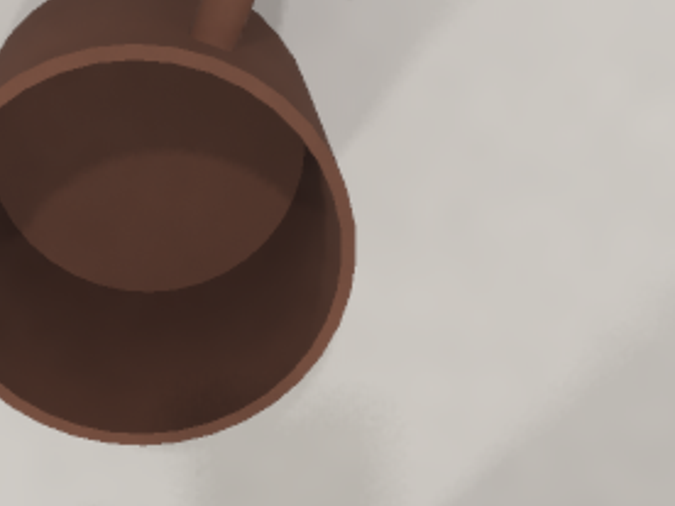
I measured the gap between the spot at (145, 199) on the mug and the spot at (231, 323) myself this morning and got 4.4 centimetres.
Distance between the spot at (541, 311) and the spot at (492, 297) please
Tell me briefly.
I get 1.5 centimetres.
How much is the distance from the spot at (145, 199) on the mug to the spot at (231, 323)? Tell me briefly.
Straight line: 4.4 centimetres.
